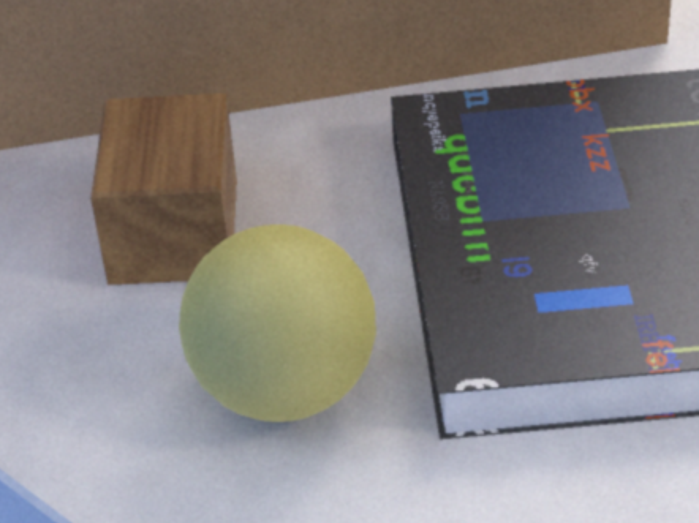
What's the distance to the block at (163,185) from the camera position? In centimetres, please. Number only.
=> 54.2
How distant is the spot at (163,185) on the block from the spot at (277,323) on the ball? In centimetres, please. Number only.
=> 8.2
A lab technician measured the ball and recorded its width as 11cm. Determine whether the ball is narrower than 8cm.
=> no
